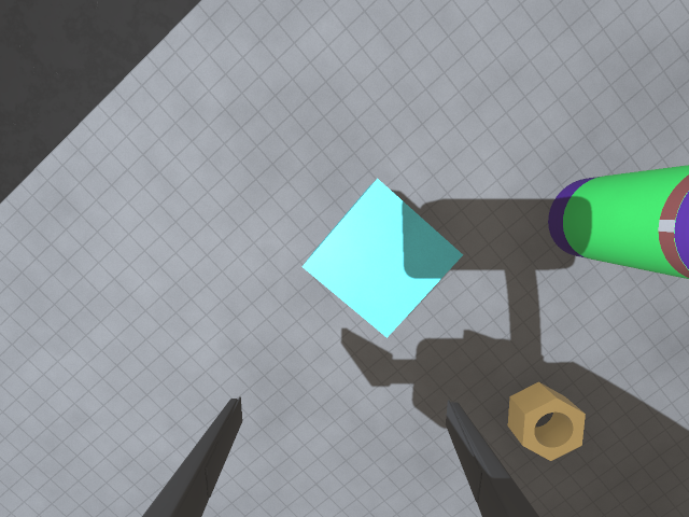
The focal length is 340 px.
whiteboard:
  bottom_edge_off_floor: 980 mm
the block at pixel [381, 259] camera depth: 164 mm
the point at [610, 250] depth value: 171 mm
